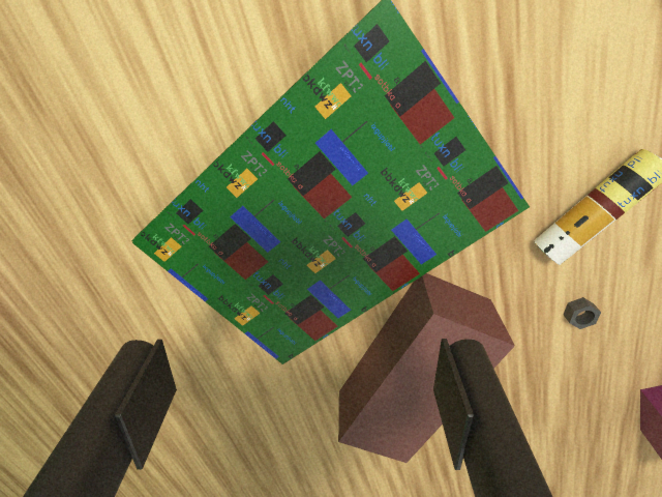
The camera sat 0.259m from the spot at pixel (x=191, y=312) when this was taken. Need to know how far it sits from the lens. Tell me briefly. Depth: 0.259m.
